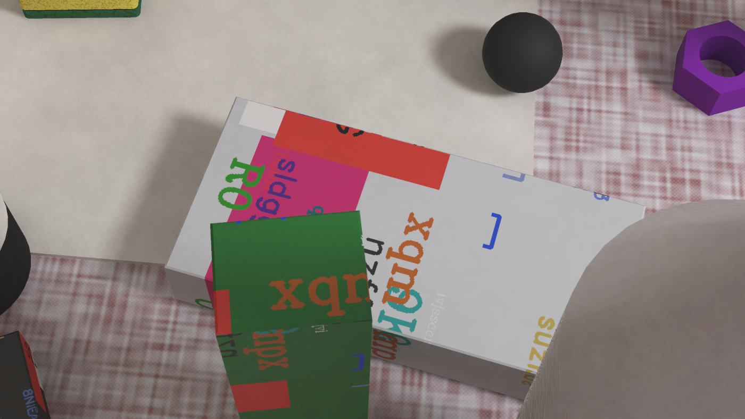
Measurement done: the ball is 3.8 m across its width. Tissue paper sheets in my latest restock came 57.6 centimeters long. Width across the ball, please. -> About 3.8 centimeters, going by the photo. Is 3.8 m a typo?
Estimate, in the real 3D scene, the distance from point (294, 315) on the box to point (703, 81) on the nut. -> 31 centimeters.
